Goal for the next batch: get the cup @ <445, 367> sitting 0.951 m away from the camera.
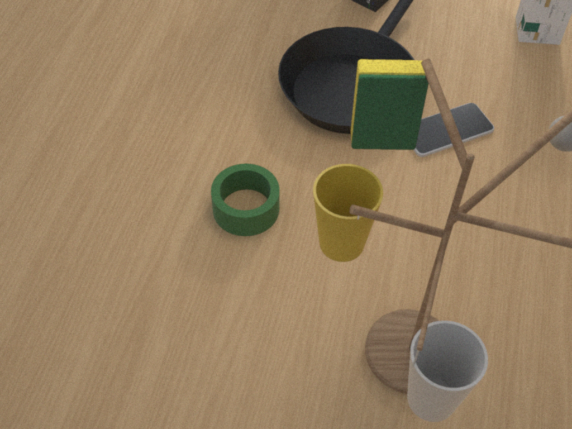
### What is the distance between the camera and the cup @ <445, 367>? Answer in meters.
0.86

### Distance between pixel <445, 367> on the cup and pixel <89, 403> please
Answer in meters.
0.467

